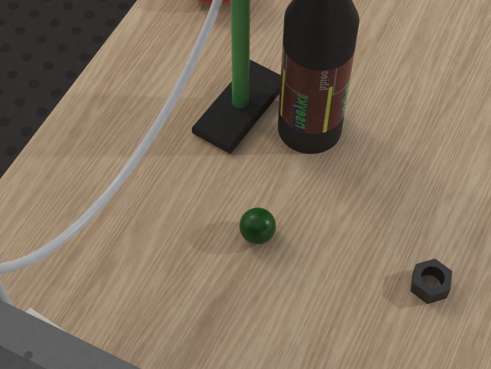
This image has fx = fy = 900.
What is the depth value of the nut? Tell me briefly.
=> The depth is 952mm.
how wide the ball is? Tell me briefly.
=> Maybe 39mm.
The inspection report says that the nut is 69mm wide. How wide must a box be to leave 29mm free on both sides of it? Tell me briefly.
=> Going by the figure you gave, it's 127mm.
